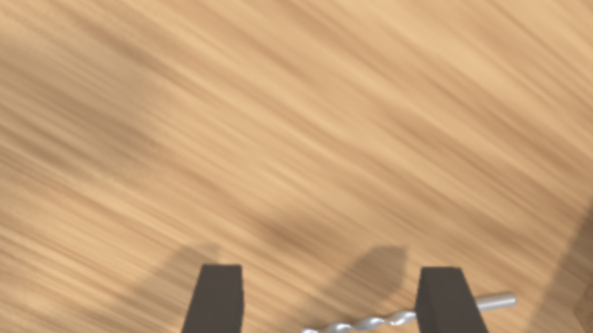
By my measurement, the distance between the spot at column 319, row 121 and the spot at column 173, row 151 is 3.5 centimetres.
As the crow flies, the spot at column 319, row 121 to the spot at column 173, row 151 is 3.5 centimetres.
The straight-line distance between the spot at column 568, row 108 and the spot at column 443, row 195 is 3.4 centimetres.
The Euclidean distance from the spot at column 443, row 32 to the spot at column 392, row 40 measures 1.1 centimetres.
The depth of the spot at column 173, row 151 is 12.3 centimetres.
